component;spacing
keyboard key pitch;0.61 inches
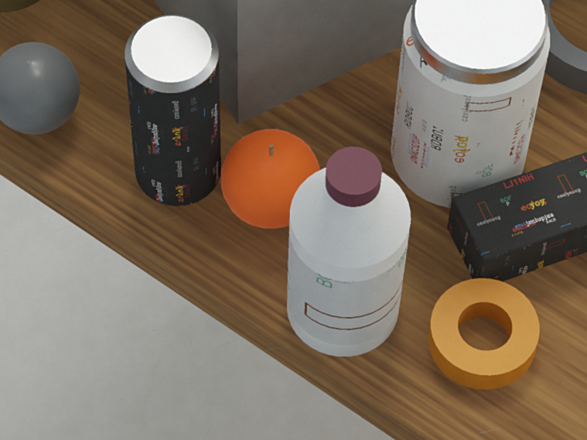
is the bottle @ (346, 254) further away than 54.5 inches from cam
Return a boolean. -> false
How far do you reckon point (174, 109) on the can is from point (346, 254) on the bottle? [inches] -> Looks like 5.3 inches.
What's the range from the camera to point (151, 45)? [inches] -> 46.7 inches or so.
